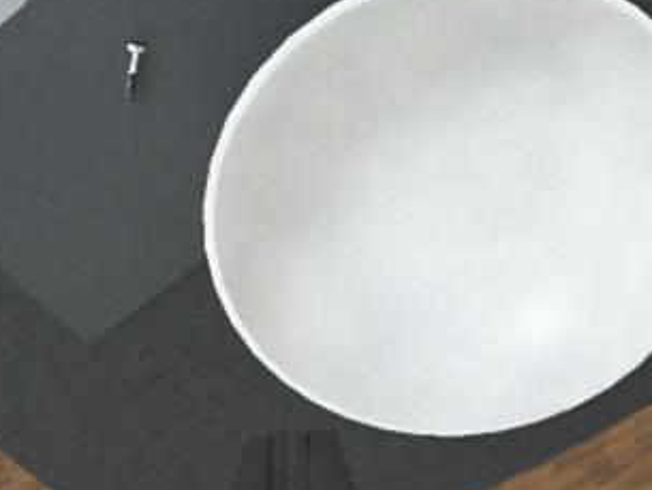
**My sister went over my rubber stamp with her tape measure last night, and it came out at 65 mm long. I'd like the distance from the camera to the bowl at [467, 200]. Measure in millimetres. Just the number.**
294

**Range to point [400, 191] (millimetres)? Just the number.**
293

